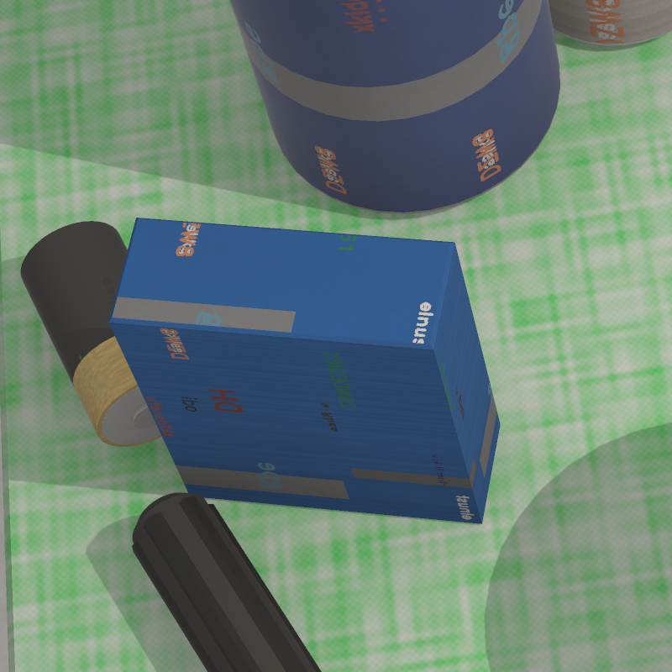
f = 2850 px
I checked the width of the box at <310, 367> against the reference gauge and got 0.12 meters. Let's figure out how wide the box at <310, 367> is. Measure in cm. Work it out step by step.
Physical size = 12.0 cm (given)
No estimate is needed, so the answer is 12.0 cm.
